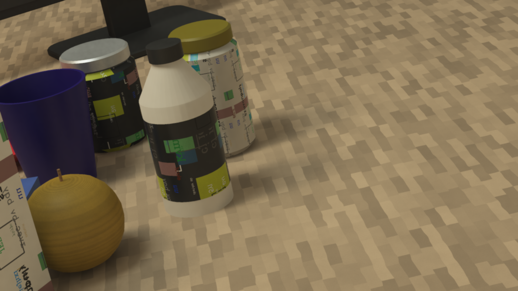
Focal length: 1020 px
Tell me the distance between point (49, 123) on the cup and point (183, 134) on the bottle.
0.155 metres
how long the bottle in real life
0.154 metres
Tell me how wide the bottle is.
0.061 metres
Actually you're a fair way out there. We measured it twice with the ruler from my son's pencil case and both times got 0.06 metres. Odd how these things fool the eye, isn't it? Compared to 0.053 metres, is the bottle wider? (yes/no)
yes
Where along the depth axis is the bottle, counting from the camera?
0.832 metres
